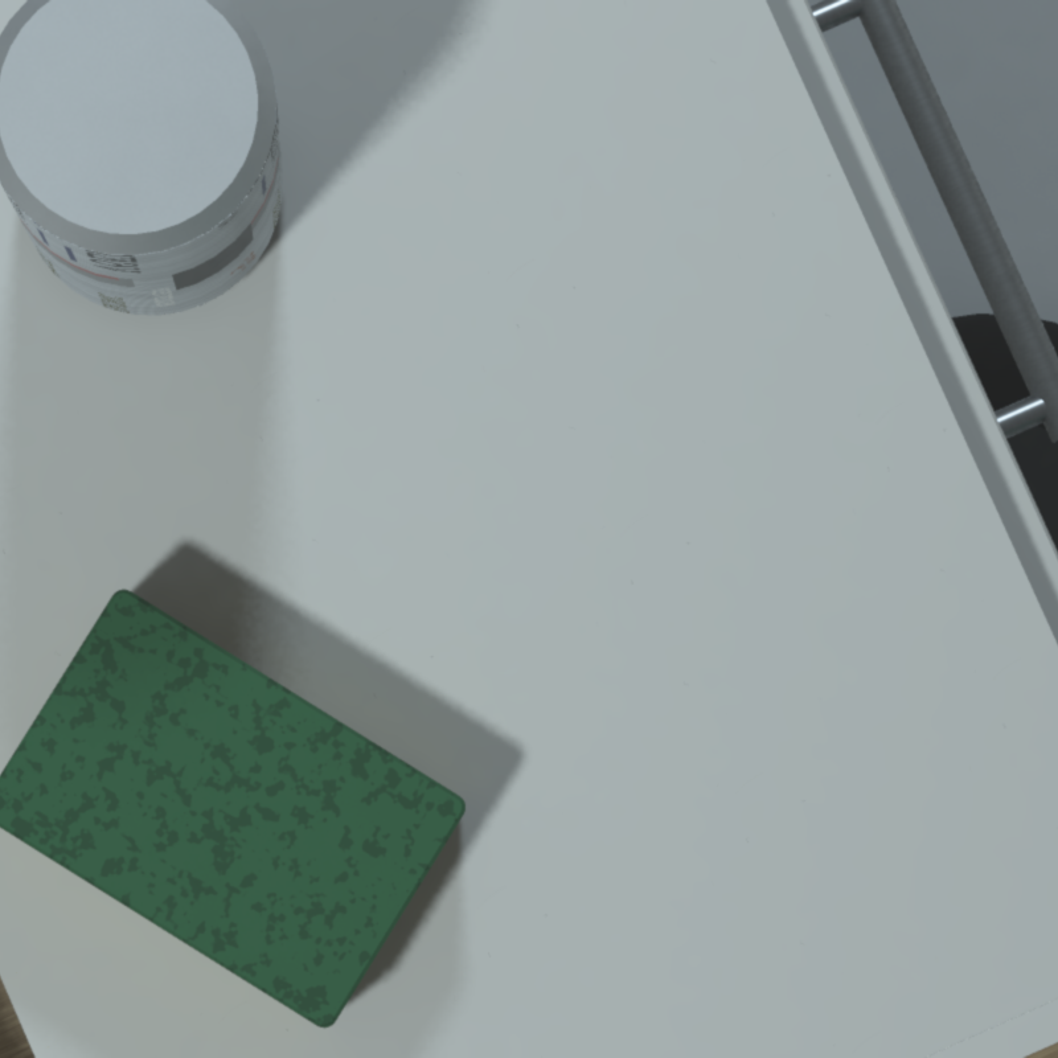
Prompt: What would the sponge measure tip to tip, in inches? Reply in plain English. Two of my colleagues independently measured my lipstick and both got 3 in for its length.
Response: Along its longest axis, the sponge measures 3.9 in.

